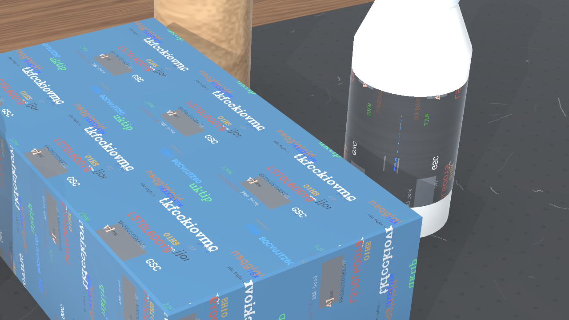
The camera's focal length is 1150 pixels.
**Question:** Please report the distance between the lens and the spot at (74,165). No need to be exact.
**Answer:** ~37 cm

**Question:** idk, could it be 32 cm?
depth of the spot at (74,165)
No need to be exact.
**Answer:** ~37 cm

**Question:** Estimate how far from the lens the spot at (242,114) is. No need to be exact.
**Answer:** ~40 cm

